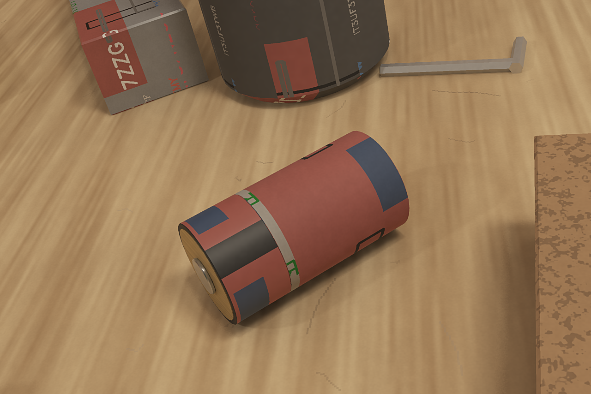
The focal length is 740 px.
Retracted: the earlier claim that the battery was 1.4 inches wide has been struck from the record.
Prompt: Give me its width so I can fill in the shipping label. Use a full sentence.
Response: For the battery, the width is 1.3 inches.

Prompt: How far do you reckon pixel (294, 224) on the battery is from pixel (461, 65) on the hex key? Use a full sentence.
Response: Between pixel (294, 224) on the battery and pixel (461, 65) on the hex key, the distance is 5.2 inches.

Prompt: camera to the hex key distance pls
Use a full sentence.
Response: Seen from the camera, the hex key lies at a depth of 11.7 inches.

